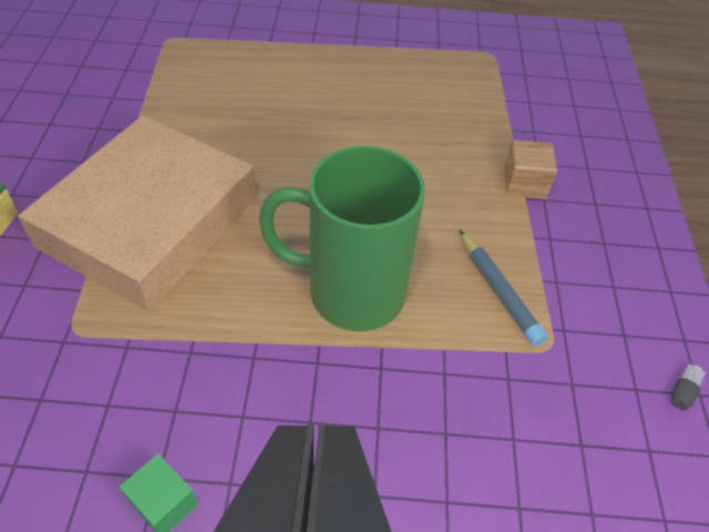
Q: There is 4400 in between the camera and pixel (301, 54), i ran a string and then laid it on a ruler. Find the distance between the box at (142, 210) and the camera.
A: Approximately 19.4 in.
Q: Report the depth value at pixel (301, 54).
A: About 27.1 in, going by the photo. Is 4400 in a typo?
